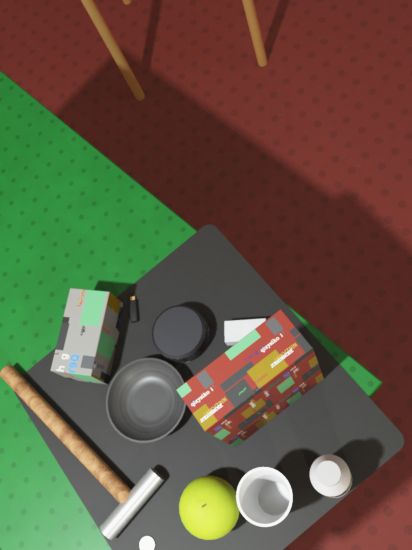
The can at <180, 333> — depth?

39.7 inches

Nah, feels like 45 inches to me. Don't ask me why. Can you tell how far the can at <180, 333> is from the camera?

39.7 inches

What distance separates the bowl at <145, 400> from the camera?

40 inches

